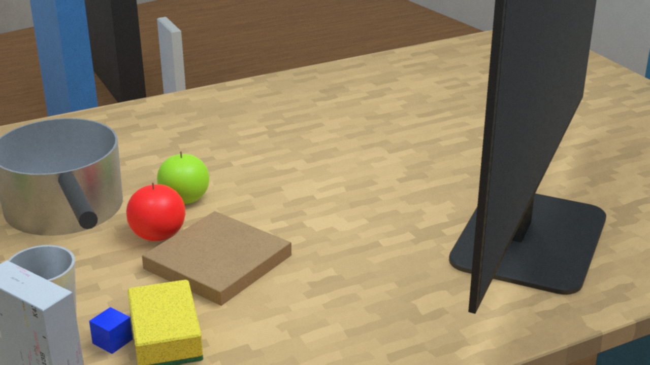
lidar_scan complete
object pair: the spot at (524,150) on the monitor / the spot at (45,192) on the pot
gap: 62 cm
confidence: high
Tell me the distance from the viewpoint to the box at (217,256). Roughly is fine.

around 123 cm

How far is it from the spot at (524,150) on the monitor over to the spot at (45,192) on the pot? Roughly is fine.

62 cm

